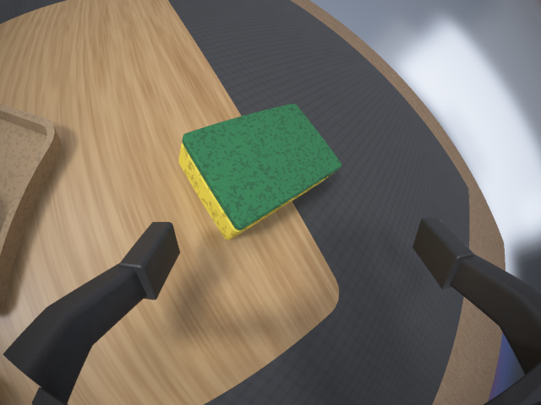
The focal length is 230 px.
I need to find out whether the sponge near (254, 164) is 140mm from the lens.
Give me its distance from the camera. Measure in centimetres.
The sponge near (254, 164) sits about 12.4 centimeters away.
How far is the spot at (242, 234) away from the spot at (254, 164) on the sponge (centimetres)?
They're about 4.2 centimeters apart.
